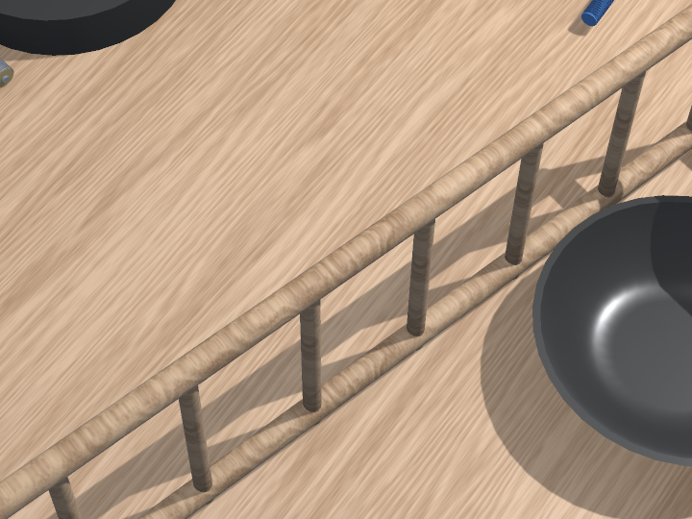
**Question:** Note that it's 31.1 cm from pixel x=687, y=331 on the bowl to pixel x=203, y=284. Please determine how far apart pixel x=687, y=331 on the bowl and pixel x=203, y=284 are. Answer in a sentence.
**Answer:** I get 31.1 cm.

